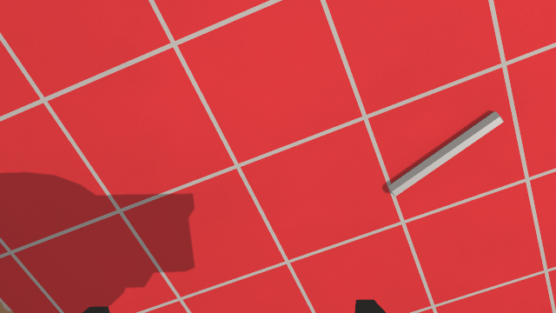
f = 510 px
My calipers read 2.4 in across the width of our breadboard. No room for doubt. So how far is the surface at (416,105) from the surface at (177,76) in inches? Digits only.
3

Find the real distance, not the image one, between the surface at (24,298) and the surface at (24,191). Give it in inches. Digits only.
2

